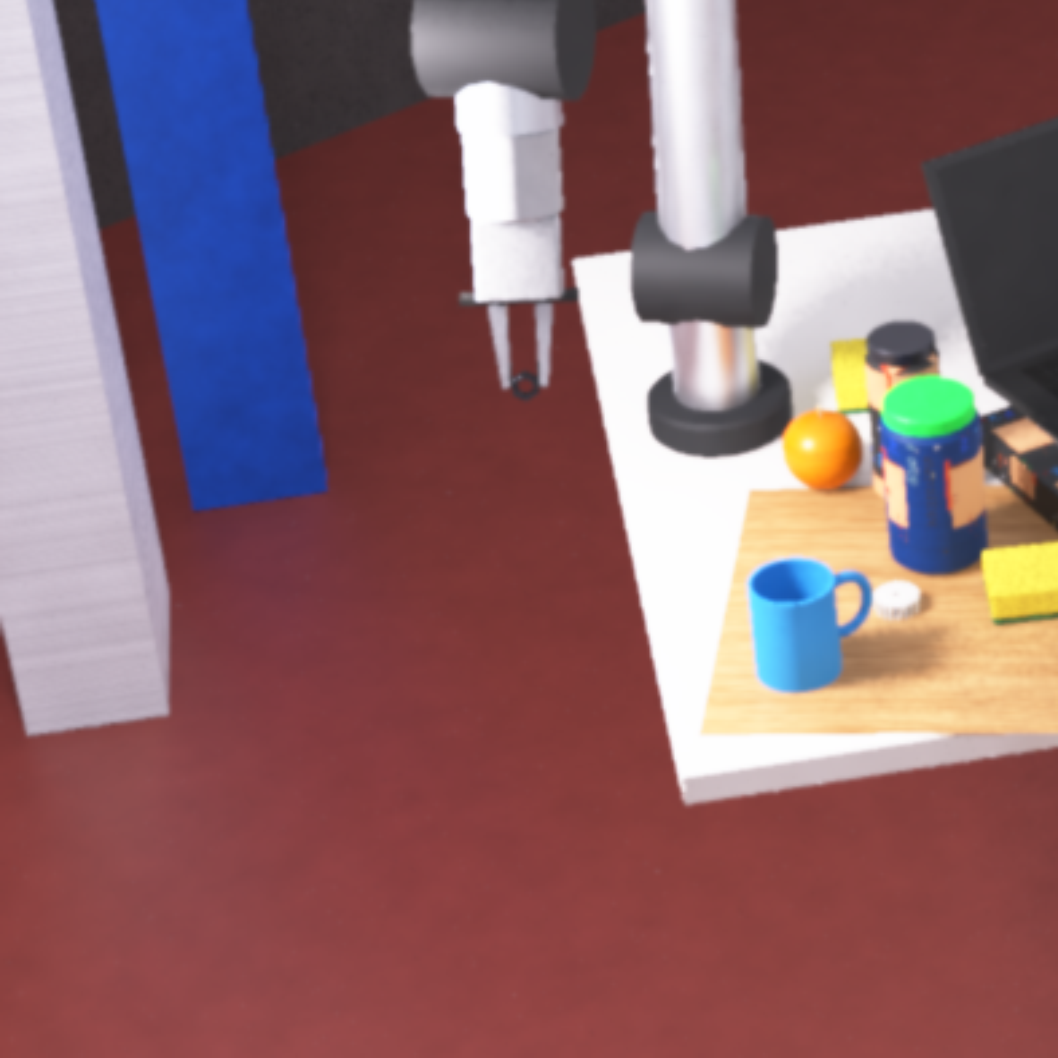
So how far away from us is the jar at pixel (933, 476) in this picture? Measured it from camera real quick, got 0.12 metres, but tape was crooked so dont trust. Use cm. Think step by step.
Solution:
True span ≈ 16.3 cm
Edge pixels: (927, 376), (939, 572)
Span in the image = √((939 - 927)² + (572 - 376)²) = 196 px
Focal length ≈ 3730 px
Distance = focal length × true span / span in the image = 3730 × 16.3 / 196 = 310.2 cm
